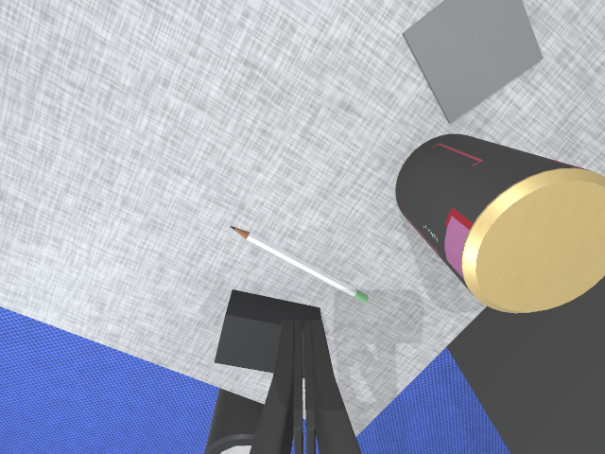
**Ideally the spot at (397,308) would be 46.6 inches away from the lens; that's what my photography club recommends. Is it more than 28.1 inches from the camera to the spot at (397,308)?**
No

